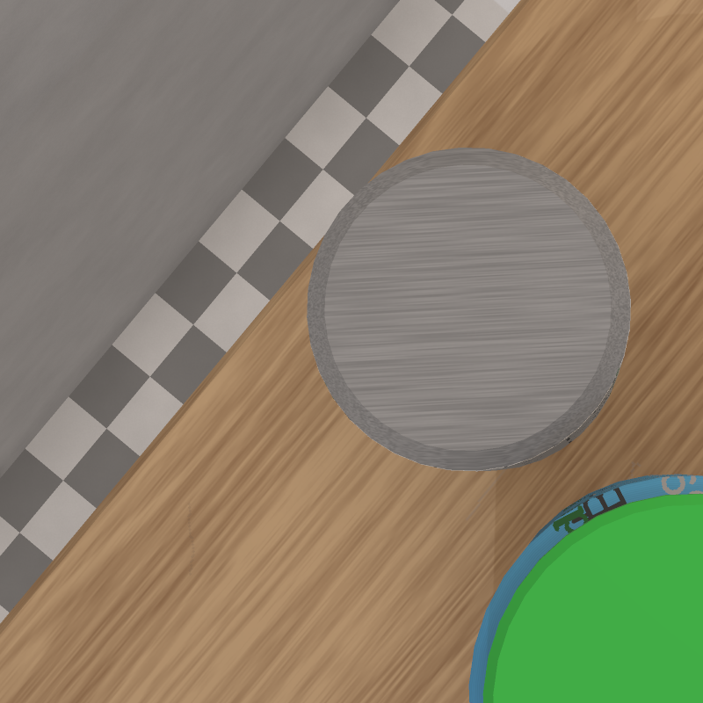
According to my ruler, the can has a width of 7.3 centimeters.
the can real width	7.3 centimeters
